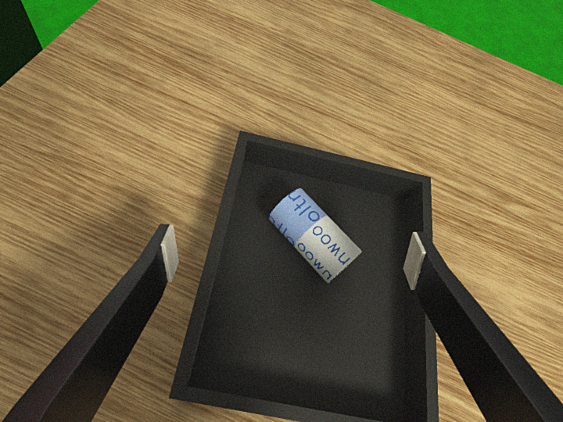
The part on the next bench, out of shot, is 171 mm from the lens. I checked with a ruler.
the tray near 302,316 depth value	210 mm
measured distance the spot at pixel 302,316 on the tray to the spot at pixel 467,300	96 mm
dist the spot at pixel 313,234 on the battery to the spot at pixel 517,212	166 mm
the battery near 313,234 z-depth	206 mm
